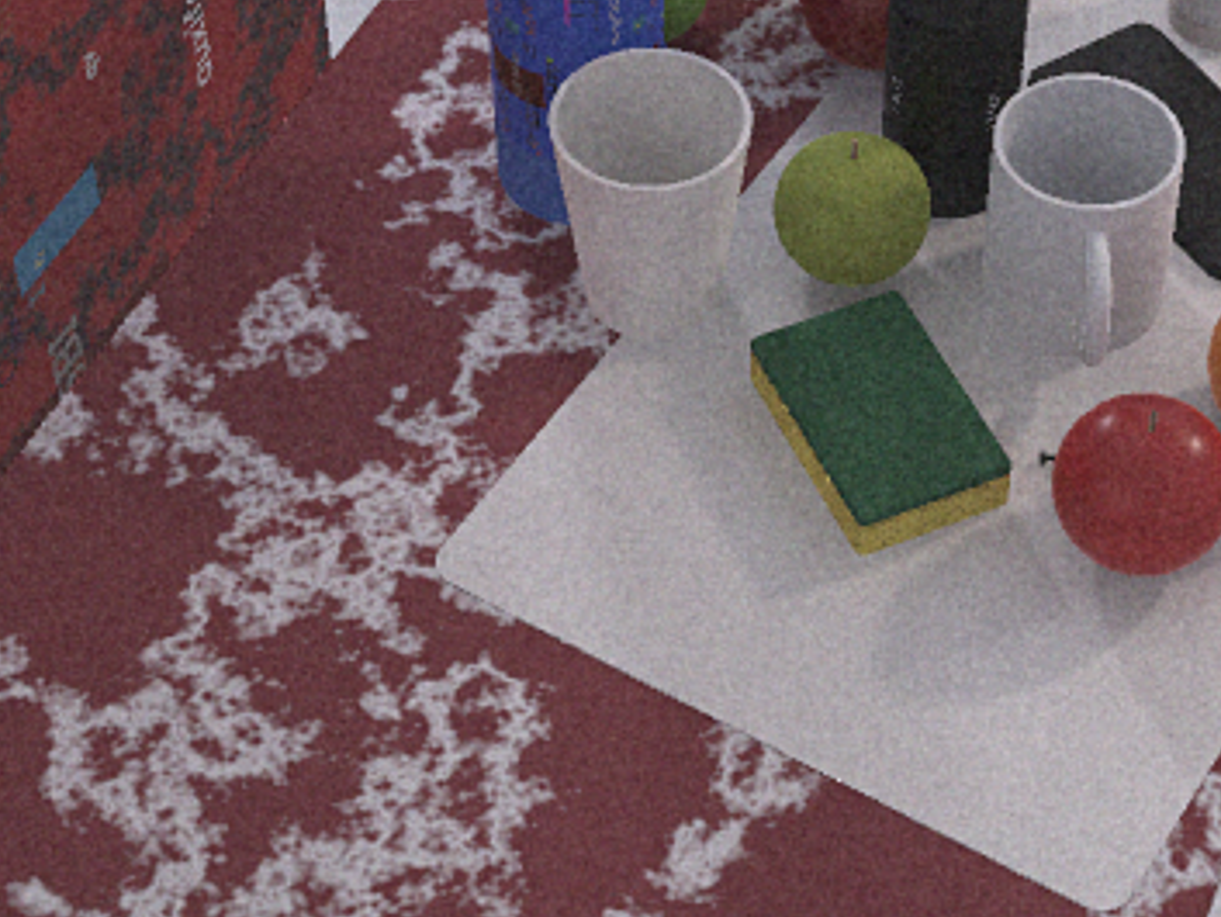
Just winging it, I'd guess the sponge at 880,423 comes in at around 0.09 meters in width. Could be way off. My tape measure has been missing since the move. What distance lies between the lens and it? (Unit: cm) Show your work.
True size ≈ 7.5 cm
Endpoints: (803, 466), (954, 375)
Size in the image = √((954 - 803)² + (466 - 375)²) = 176 px
Focal length ≈ 3370 px
Depth = focal length · true size / size in the image = 3370 · 7.5 / 176 = 143.6 cm
